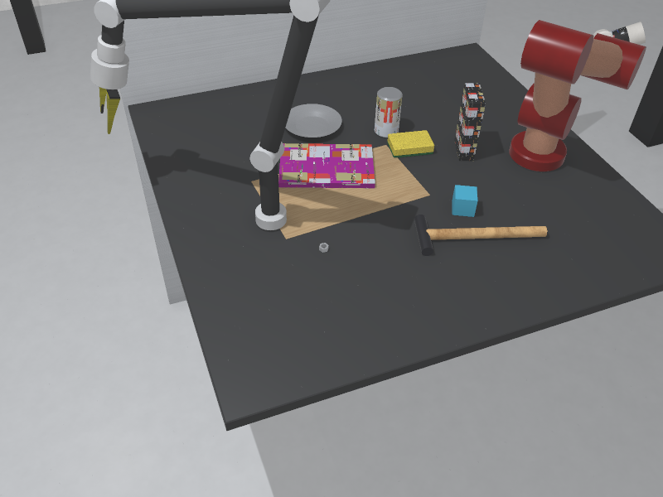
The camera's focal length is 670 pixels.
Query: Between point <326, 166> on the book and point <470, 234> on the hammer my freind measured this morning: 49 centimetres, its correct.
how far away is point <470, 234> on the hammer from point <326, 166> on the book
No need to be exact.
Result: It's 49 centimetres, as stated.
